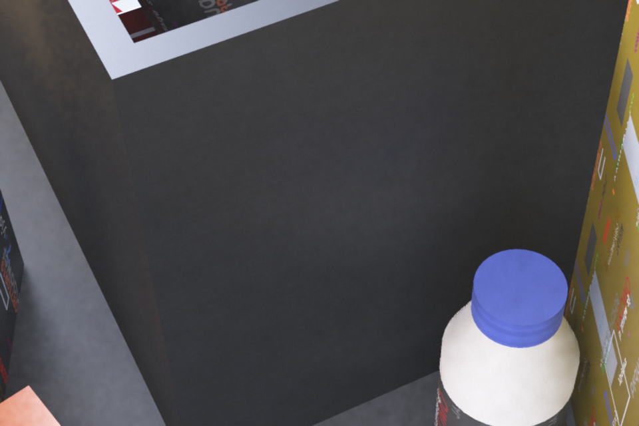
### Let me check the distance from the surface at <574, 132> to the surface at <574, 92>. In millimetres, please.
approximately 22 mm

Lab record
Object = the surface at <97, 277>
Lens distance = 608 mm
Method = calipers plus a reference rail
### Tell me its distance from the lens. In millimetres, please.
608 mm

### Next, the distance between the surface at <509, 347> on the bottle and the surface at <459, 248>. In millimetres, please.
approximately 71 mm

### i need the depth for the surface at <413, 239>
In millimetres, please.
approximately 501 mm

